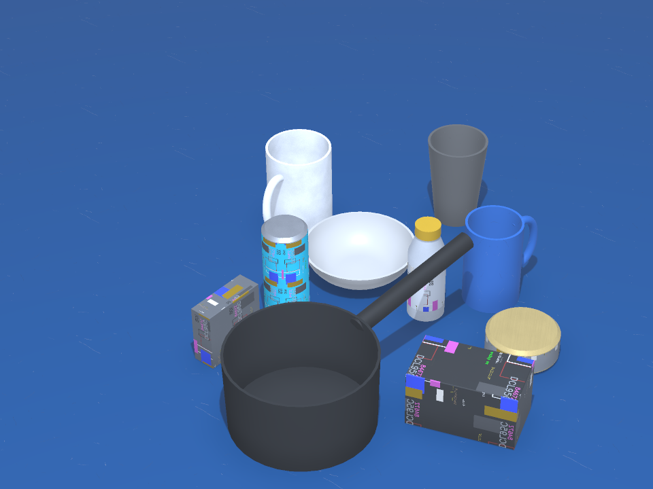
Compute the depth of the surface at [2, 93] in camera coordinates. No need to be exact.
About 8 ft from the camera.
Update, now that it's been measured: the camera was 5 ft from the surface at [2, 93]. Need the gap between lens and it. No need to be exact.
5 ft from the camera.
